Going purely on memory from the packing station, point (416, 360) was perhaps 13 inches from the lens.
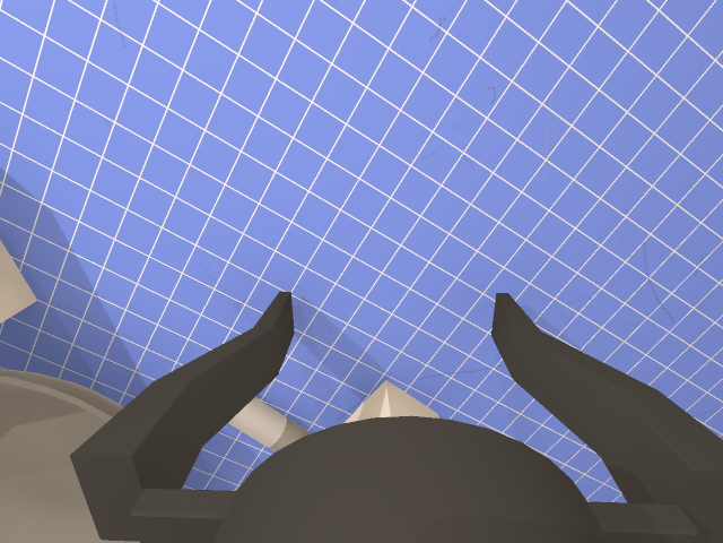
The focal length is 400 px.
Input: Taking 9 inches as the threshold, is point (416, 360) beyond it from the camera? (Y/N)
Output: N
